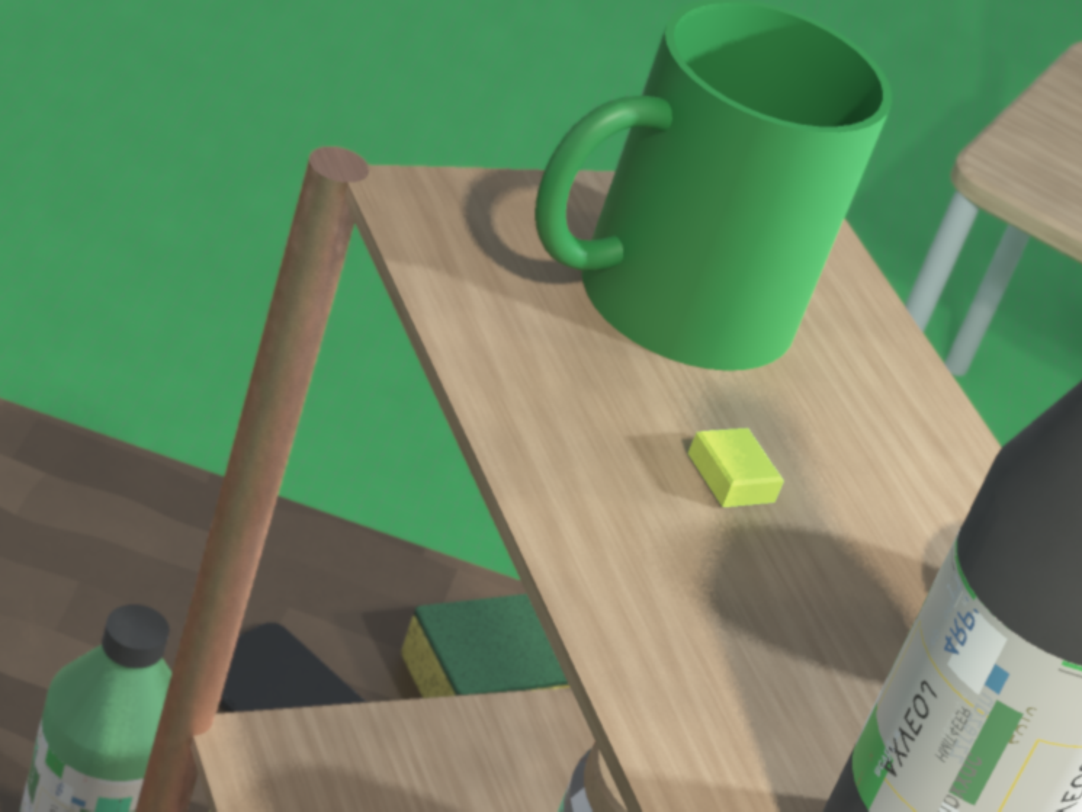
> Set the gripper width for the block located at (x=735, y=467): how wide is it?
roughly 21 mm
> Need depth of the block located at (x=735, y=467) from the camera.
Around 794 mm.
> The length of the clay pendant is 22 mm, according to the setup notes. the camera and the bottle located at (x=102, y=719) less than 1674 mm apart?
Yes.
